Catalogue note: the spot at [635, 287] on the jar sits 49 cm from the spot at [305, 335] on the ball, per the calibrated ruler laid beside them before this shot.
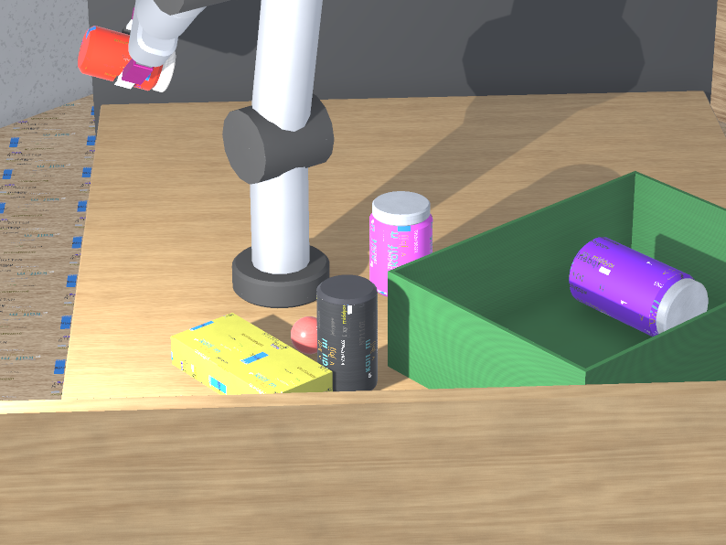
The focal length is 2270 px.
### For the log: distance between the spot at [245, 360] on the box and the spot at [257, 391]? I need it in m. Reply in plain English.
Straight-line distance, the spot at [245, 360] on the box to the spot at [257, 391]: 0.09 m.

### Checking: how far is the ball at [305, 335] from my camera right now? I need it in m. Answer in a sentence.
The camera sees the ball at [305, 335] at a depth of 3.33 m.

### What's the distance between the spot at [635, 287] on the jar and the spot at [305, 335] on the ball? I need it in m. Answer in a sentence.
The spot at [635, 287] on the jar and the spot at [305, 335] on the ball are 0.49 m apart.

